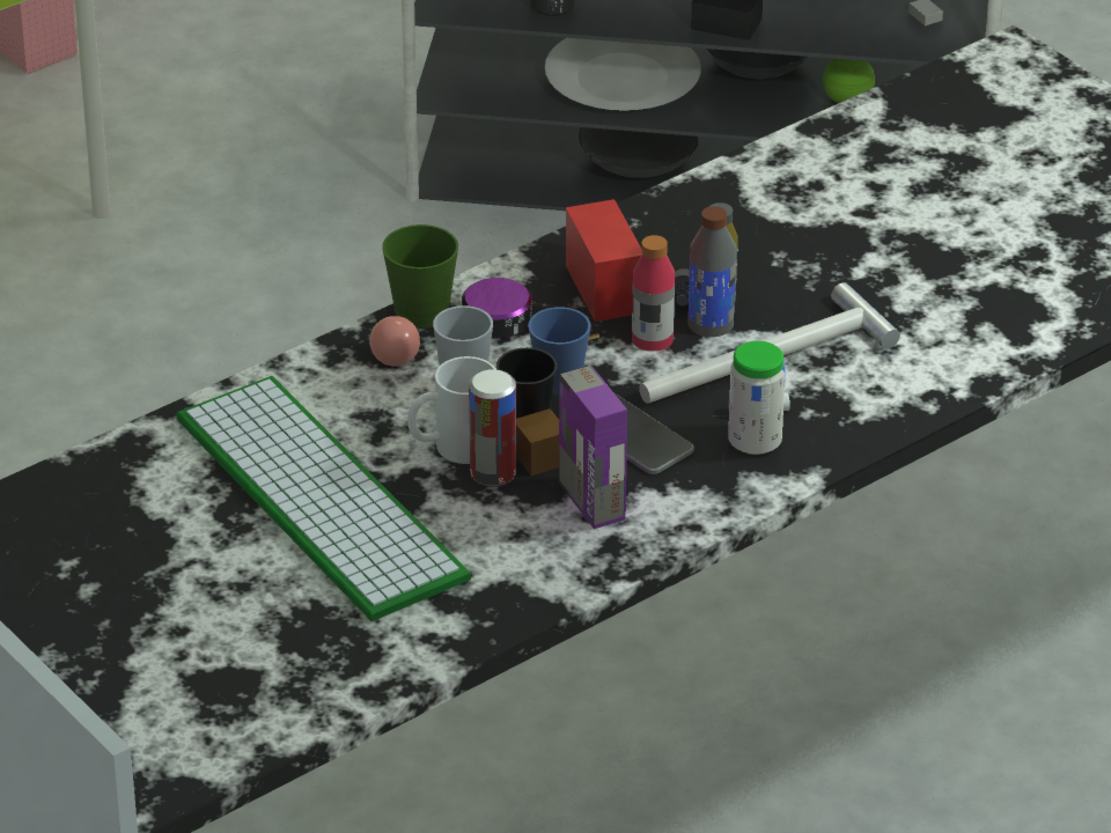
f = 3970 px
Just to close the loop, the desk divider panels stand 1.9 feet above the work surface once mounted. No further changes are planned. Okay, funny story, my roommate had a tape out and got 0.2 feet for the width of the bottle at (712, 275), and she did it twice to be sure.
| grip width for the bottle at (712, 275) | 0.2 feet |
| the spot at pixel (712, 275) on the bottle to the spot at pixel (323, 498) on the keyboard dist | 2.1 feet |
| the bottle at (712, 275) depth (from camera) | 17.6 feet |
